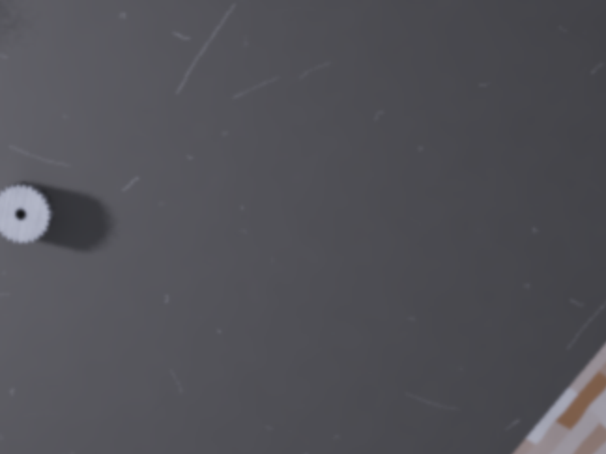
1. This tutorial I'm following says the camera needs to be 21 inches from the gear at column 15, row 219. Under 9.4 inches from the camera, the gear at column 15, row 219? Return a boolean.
false
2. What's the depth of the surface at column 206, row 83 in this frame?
approximately 13.9 inches
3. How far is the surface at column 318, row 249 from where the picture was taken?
approximately 14.7 inches
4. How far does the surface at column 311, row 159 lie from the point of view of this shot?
approximately 14.4 inches
